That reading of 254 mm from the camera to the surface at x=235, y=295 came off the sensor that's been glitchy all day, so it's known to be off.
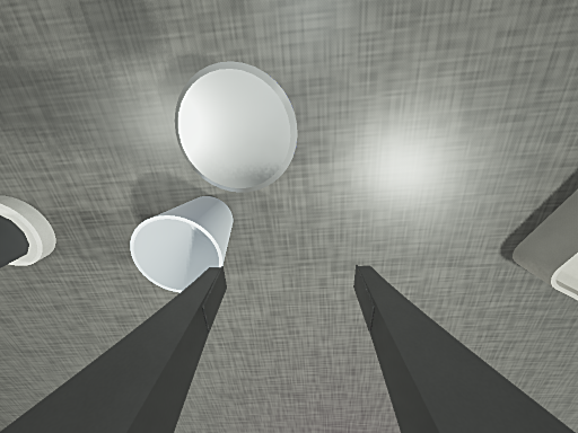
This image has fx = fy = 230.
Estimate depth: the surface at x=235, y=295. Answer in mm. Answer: 328
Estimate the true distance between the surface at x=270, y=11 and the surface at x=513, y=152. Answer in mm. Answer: 278
